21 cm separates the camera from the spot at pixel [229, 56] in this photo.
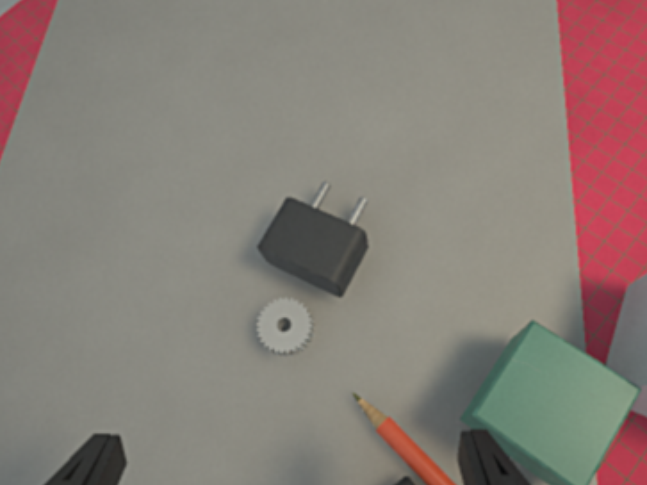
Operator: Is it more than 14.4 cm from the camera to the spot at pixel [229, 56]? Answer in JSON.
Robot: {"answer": true}
